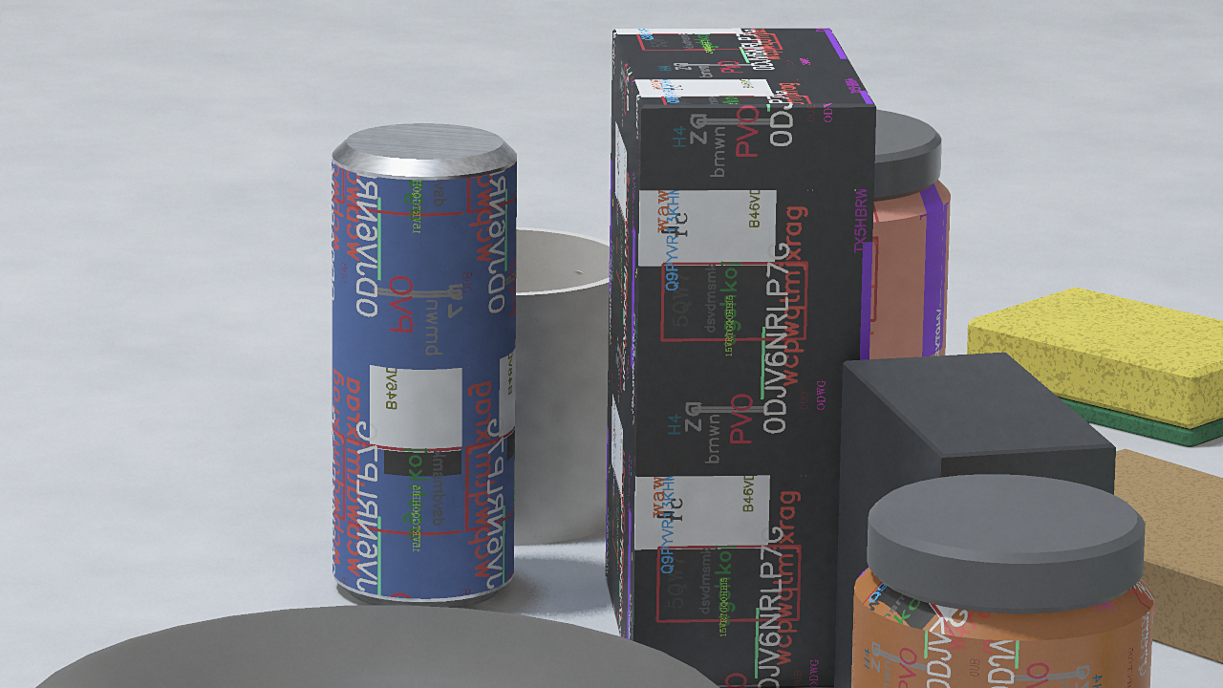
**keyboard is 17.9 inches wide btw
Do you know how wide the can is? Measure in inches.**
Just about 2.1 inches.

